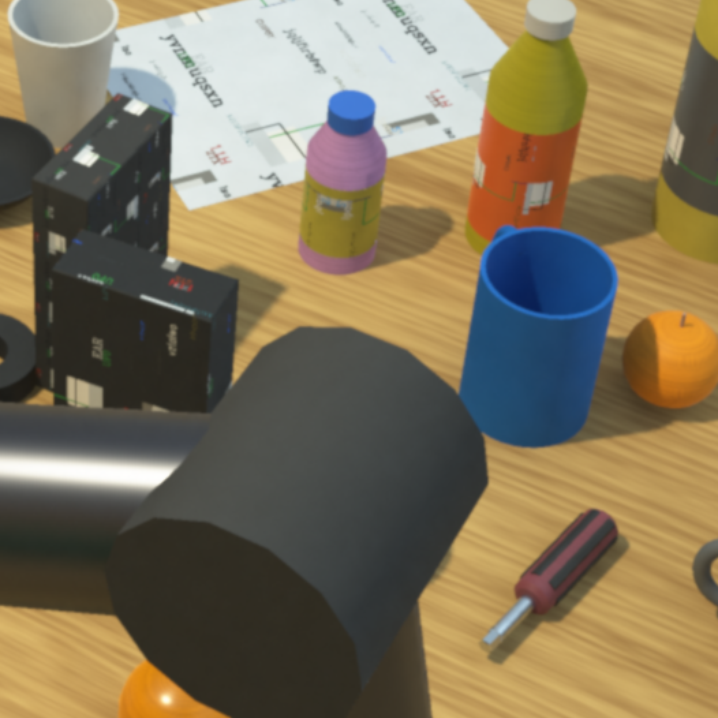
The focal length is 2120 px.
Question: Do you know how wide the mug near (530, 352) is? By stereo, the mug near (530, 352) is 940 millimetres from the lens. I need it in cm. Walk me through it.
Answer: Distance ≈ 94.0 cm, as given
Edges: (469, 326), (602, 349)
Size in pixels = √((602 − 469)² + (349 − 326)²) = 135 px
Physical size = distance × size in pixels / focal length = 94.0 × 135 / 2120 = 6.0 cm
